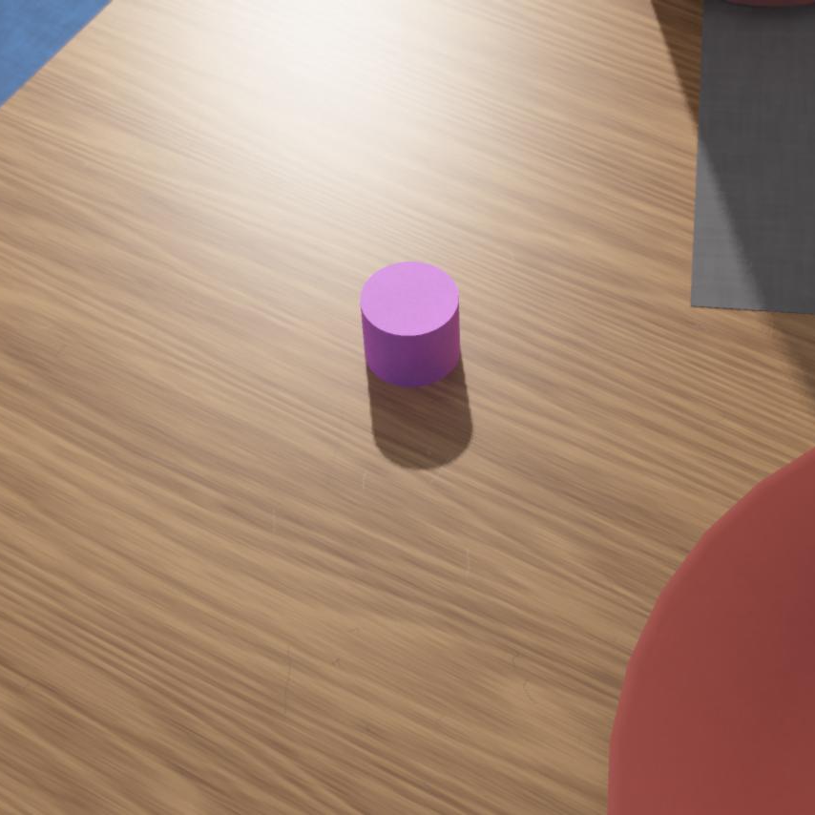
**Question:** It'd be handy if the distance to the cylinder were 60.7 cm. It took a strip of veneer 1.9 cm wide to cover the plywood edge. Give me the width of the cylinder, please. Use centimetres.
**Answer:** Around 2.4 cm across.

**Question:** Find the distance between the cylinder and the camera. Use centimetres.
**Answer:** I'd say 49.9 cm.

